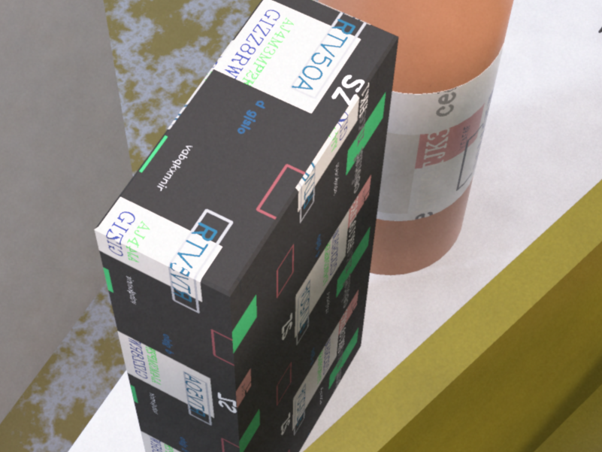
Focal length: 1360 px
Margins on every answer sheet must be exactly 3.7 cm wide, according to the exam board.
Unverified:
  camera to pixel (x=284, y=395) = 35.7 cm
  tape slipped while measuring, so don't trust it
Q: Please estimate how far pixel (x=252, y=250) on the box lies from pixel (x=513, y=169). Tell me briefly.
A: Around 25 cm, point to point.
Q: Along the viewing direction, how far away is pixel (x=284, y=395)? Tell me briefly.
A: The camera is 40.9 cm from pixel (x=284, y=395).
